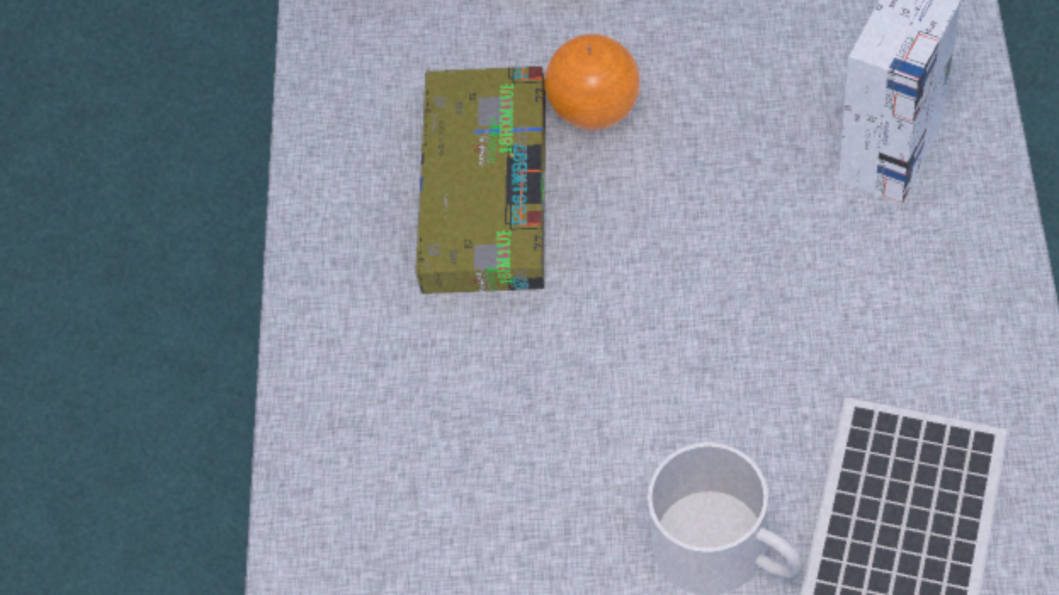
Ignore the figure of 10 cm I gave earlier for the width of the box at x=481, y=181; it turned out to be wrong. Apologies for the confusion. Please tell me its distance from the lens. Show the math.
Actual span ≈ 10.4 cm
Endpoints: (420, 180), (544, 180)
Apparent span = 544 - 420 = 124 px
Focal length ≈ 1860 px
Depth = focal length * actual span / apparent span = 1860 * 10.4 / 124 = 156.0 cm
